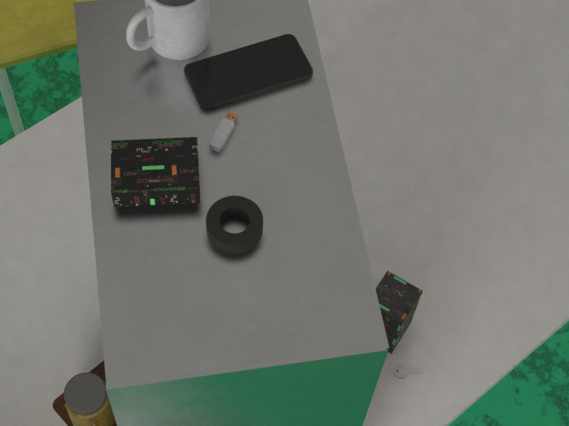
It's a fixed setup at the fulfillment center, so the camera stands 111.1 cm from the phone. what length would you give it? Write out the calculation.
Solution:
Depth = 111.1 cm (as stated)
Opposite edges: (191, 89), (304, 53)
Apparent size = sqrt((304 - 191)^2 + (89 - 53)^2) = 119 px
Focal length ≈ 1020 px
Real size = depth * apparent size / focal length = 111.1 * 119 / 1020 = 13.0 cm
